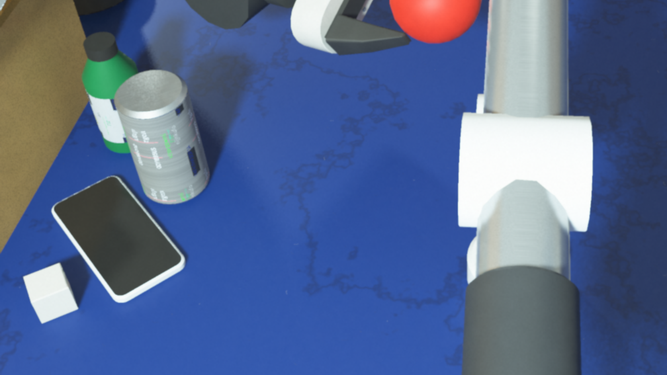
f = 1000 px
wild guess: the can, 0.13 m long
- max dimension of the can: 0.131 m
